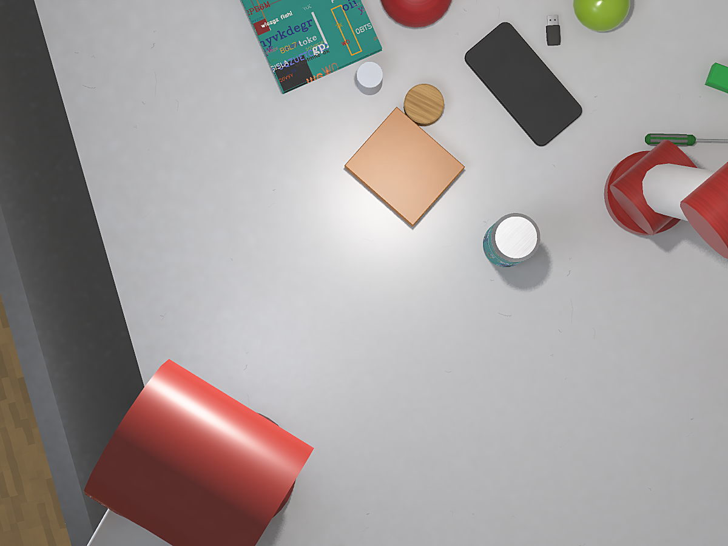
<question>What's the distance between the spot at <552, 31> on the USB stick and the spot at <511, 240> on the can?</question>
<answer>Measured in 3D, the distance from the spot at <552, 31> on the USB stick to the spot at <511, 240> on the can is 0.29 m.</answer>
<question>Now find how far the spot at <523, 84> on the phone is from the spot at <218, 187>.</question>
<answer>Straight-line distance, the spot at <523, 84> on the phone to the spot at <218, 187>: 0.37 m.</answer>
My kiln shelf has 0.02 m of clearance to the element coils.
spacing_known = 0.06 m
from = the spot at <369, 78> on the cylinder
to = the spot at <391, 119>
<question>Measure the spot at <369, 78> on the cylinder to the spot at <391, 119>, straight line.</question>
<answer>Measured point to point, the spot at <369, 78> on the cylinder and the spot at <391, 119> are 0.06 m apart.</answer>
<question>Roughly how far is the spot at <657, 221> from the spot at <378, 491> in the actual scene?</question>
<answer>A string stretched from the spot at <657, 221> to the spot at <378, 491> would measure 0.46 m.</answer>
